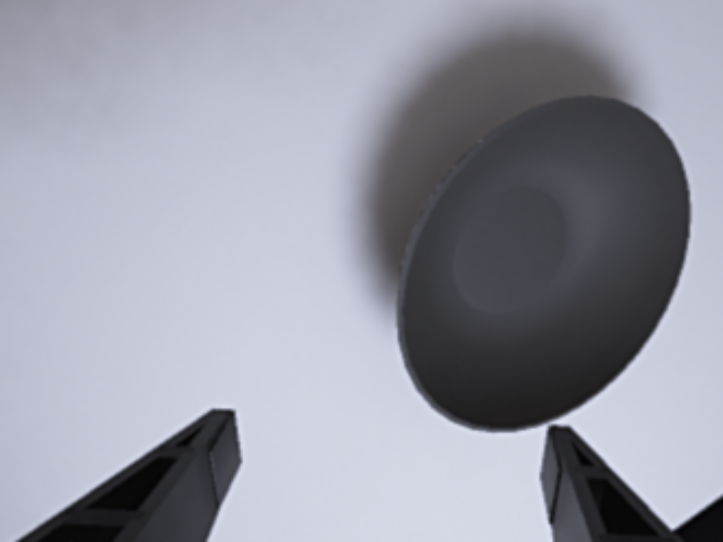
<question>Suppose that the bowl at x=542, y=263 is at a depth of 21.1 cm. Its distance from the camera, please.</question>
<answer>21.1 cm</answer>
